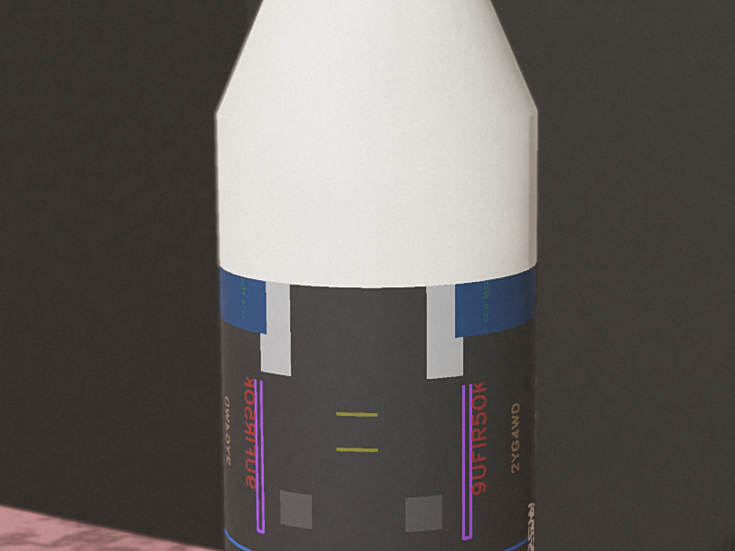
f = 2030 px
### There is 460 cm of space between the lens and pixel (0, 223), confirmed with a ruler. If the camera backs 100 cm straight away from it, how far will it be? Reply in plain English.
That would be 560 cm.

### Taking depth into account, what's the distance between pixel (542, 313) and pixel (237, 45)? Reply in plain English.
The distance from pixel (542, 313) to pixel (237, 45) is 298 cm.

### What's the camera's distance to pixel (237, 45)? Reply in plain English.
The depth at pixel (237, 45) is 432 cm.

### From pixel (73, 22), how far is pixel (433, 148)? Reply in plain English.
In the real scene, pixel (73, 22) and pixel (433, 148) are separated by 392 cm, point to point.

